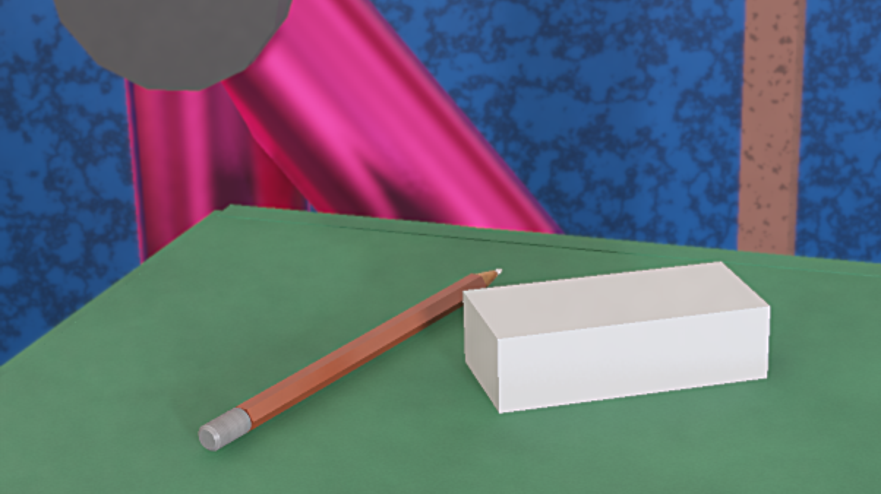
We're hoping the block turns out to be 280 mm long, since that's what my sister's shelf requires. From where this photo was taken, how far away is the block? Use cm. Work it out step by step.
True size ≈ 8.6 cm
Edge pixels: (466, 353), (769, 318)
Apparent size = √((769 - 466)² + (353 - 318)²) = 305 px
Focal length ≈ 1920 px
Depth = focal length · true size / apparent size = 1920 · 8.6 / 305 = 54.1 cm
